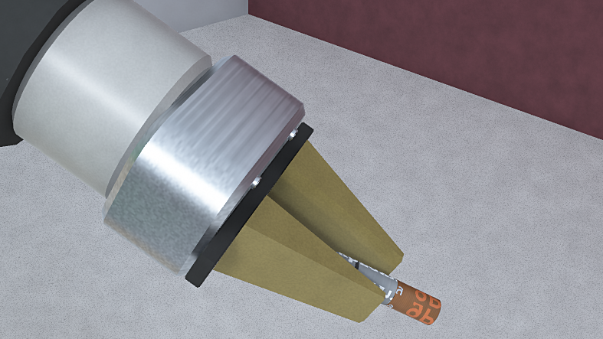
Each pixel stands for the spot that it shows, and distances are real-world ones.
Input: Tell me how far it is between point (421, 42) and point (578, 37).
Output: 20.8in.
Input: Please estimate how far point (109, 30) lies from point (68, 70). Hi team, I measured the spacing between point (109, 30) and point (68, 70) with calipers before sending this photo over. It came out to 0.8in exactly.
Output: 0.8in.
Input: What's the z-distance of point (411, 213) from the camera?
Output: 83.6in.
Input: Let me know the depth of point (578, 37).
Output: 98.5in.
